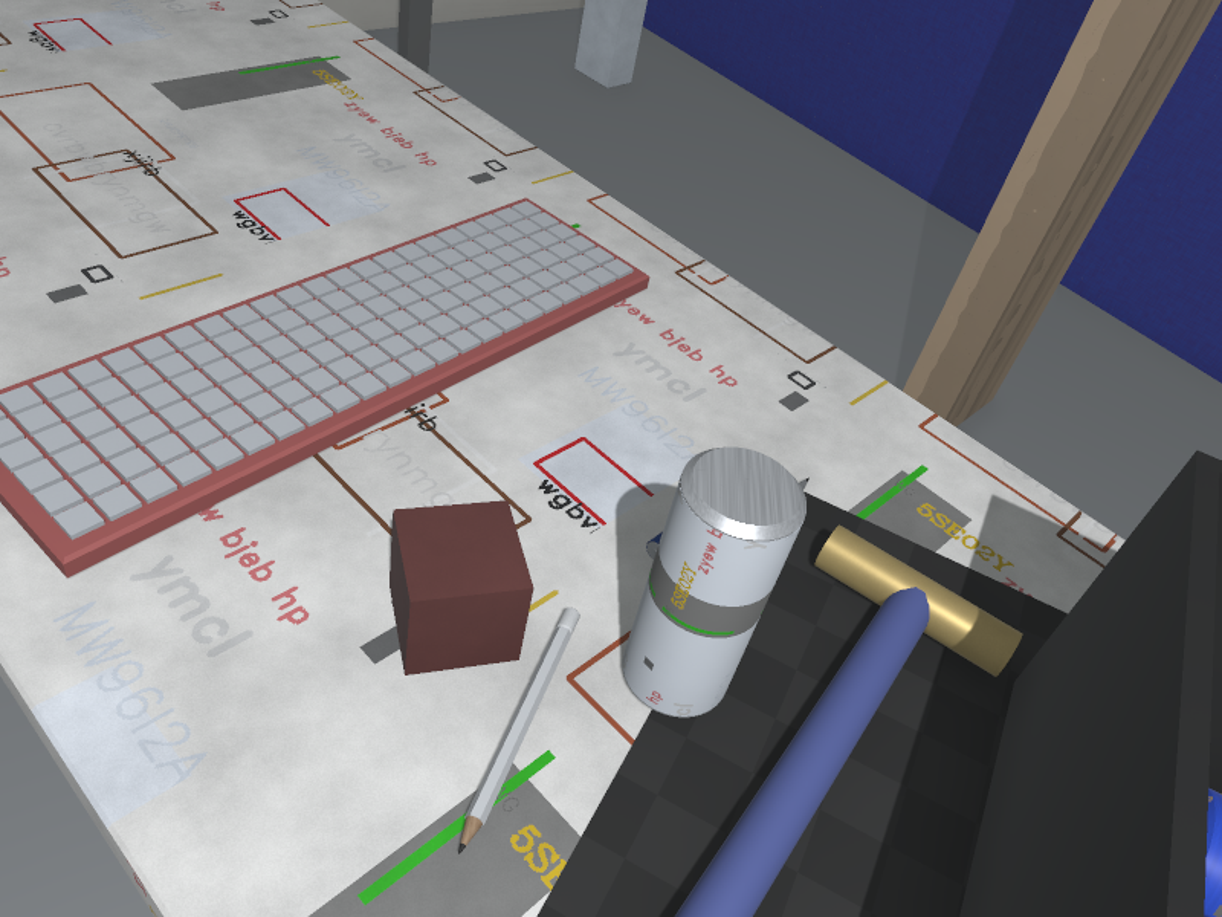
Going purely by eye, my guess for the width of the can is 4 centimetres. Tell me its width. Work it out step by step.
Depth ≈ 42.6 cm
Opposite edges: (653, 563), (766, 601)
Size in the image = √((766 − 653)² + (601 − 563)²) = 119 px
Focal length ≈ 1000 px
True size = depth × size in the image ÷ focal length = 42.6 × 119 ÷ 1000 = 5.1 cm
